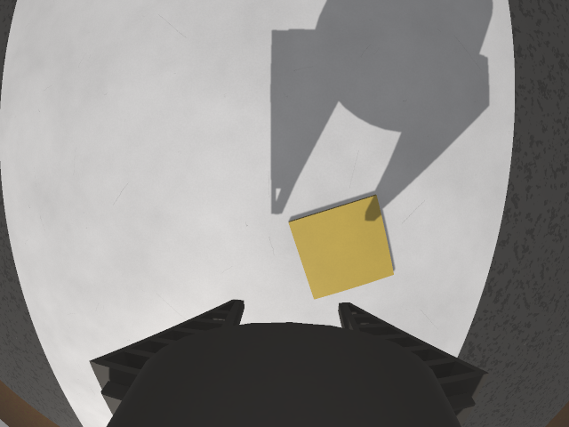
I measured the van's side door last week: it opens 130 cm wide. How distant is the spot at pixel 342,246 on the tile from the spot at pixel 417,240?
approx 4.5 cm
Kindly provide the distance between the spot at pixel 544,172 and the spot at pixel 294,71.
Somewhere around 17.9 cm.
